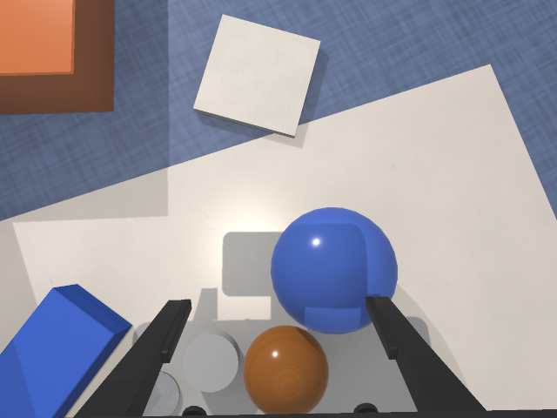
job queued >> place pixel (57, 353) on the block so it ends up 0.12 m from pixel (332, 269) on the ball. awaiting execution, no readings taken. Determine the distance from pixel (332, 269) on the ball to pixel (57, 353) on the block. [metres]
roughly 0.129 m
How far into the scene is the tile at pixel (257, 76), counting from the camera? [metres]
roughly 0.203 m
